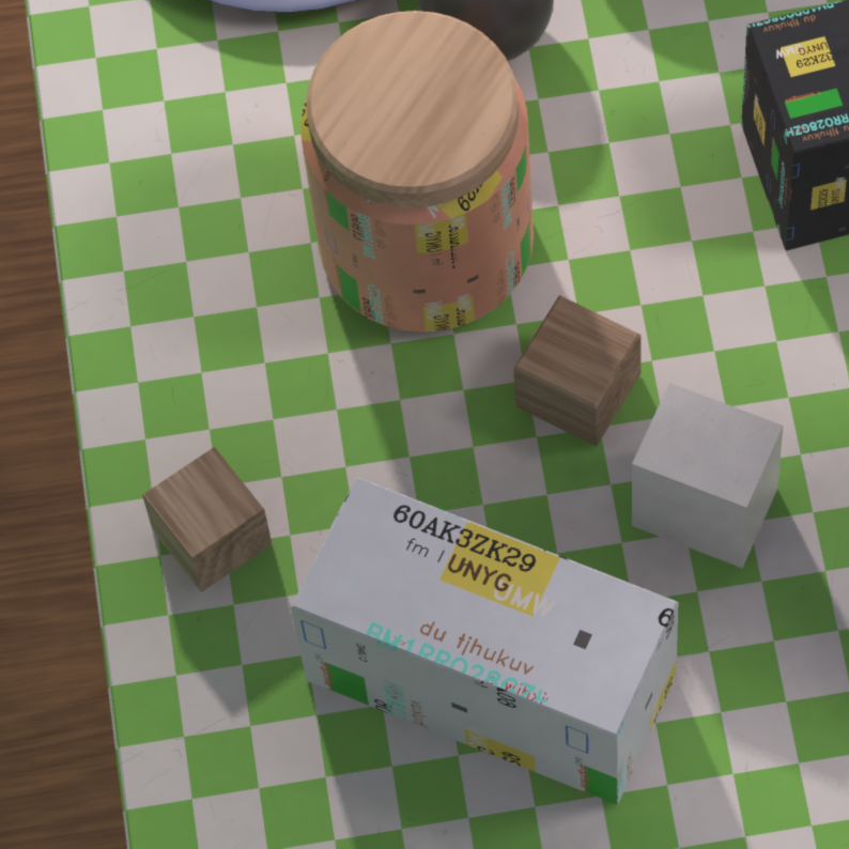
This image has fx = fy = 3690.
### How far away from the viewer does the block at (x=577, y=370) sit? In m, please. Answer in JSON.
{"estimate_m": 1.46}

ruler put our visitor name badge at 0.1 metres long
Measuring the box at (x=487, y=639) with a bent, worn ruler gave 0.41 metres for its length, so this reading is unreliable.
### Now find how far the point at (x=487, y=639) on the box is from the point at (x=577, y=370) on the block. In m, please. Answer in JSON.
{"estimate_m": 0.14}

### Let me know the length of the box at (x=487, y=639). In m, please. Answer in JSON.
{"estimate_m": 0.15}

